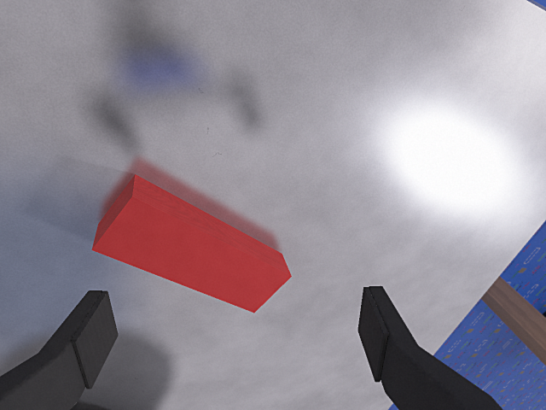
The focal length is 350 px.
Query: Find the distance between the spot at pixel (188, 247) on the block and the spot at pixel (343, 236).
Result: 4.5 inches
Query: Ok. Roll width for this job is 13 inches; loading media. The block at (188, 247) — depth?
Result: 7.6 inches
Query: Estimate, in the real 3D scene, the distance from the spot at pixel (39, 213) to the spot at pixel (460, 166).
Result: 10.4 inches
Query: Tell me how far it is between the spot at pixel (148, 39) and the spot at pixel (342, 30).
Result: 3.6 inches
